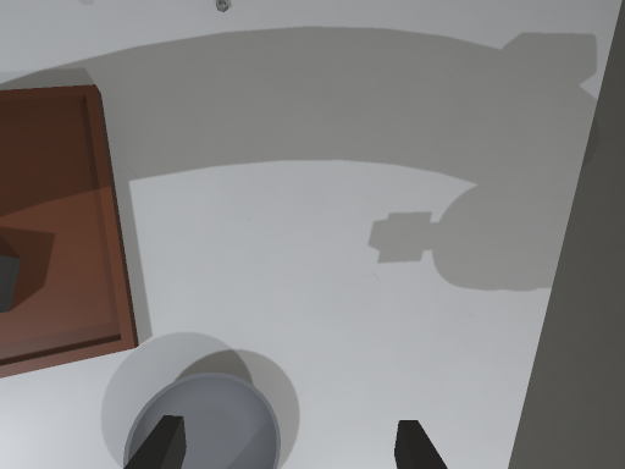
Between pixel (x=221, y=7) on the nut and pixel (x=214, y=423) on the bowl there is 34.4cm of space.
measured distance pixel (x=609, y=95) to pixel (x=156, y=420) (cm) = 181.1
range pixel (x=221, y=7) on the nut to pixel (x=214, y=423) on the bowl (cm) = 34.4
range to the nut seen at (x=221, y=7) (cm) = 34
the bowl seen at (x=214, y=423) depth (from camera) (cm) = 29.4
